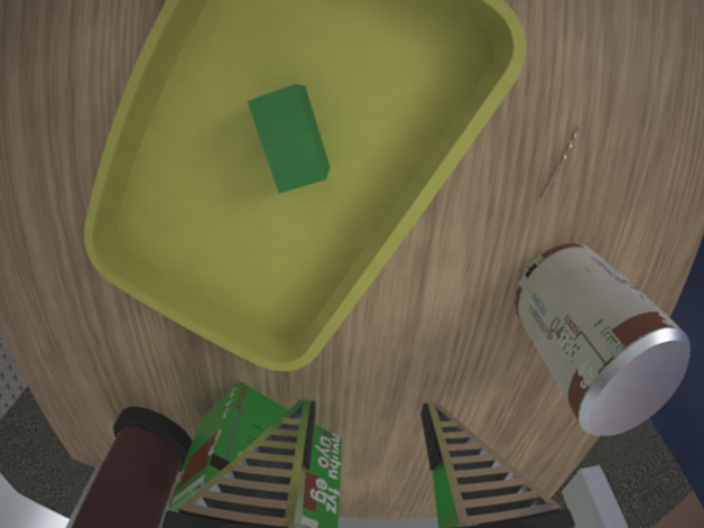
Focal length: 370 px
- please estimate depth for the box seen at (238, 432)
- approximately 239 millimeters
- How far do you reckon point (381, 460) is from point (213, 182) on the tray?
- approximately 289 millimeters
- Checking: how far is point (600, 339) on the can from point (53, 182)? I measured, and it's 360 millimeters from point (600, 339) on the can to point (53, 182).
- 360 millimeters
